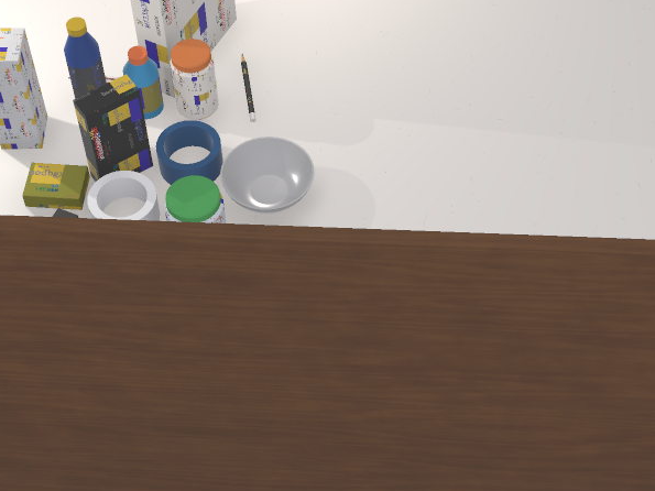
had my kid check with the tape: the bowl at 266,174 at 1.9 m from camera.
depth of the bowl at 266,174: 1.9 m
